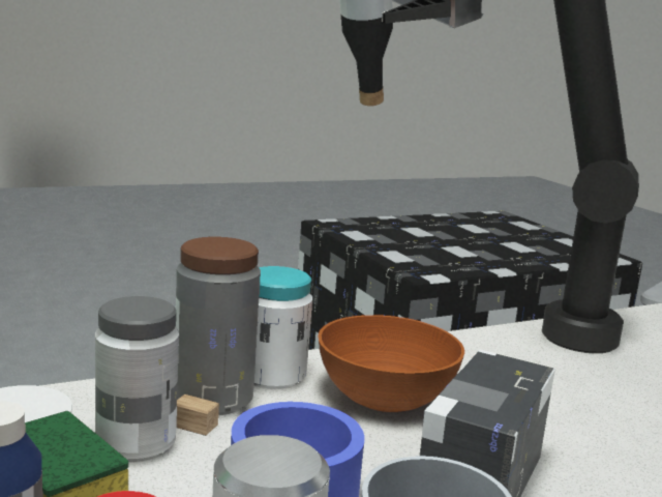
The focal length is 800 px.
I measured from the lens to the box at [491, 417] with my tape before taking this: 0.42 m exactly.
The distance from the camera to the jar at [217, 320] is 0.5 m.
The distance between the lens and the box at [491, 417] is 0.42 m.
